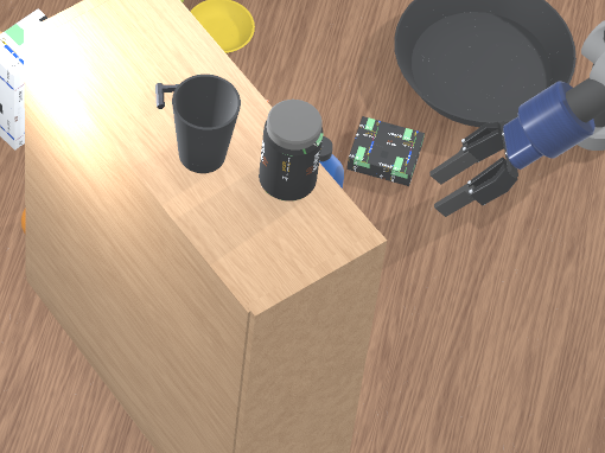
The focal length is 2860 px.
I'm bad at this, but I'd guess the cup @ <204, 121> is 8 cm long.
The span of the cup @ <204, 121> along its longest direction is 11 cm.
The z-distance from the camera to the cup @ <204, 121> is 312 cm.
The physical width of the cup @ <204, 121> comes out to 6 cm.
